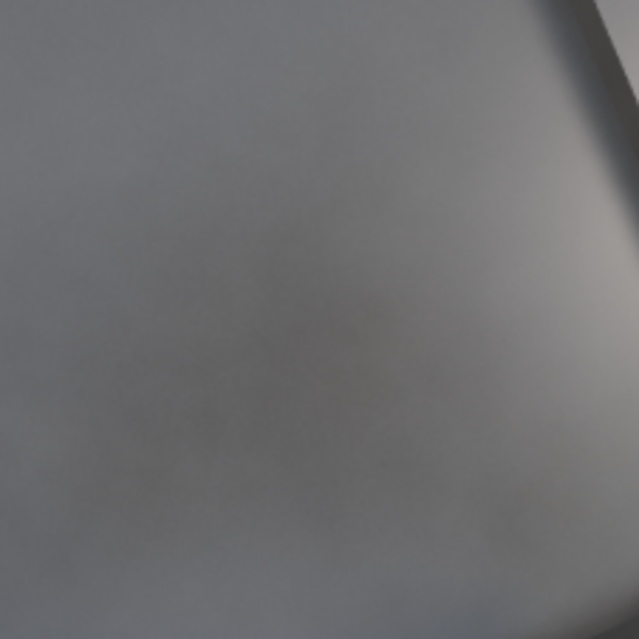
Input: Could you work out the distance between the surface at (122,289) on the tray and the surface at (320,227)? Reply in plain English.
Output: About 3 cm.
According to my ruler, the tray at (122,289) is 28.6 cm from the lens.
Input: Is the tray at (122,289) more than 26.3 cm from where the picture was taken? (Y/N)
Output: Y.
